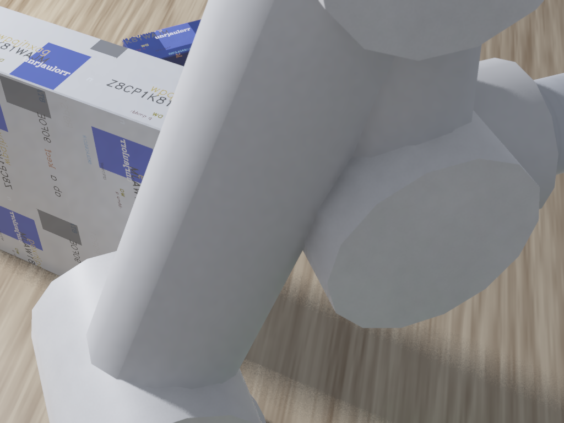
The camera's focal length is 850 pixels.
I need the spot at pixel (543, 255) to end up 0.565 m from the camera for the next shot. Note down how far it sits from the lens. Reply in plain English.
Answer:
The distance between the lens and the spot at pixel (543, 255) is 0.652 m.
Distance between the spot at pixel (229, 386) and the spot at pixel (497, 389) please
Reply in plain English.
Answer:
The direct distance between the spot at pixel (229, 386) and the spot at pixel (497, 389) works out to 0.232 m.
